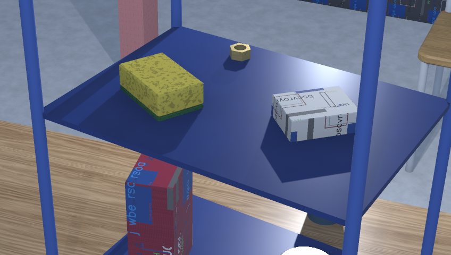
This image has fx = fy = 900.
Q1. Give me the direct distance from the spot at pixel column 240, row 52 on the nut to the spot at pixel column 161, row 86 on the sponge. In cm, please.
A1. 17.2 cm.

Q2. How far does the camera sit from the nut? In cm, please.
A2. 119 cm.

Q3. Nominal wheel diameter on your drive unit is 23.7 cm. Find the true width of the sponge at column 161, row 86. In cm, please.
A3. 7.1 cm.

